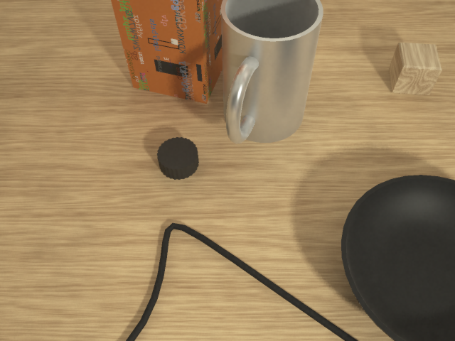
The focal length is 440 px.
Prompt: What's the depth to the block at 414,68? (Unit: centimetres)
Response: 36.5 centimeters.

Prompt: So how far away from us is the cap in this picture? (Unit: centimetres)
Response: 33.5 centimeters.

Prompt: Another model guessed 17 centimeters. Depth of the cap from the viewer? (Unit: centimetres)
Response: 33.5 centimeters.

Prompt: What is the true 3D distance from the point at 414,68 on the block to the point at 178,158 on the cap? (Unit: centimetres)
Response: 20.8 centimeters.

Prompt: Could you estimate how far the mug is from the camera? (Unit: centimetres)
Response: 29.3 centimeters.

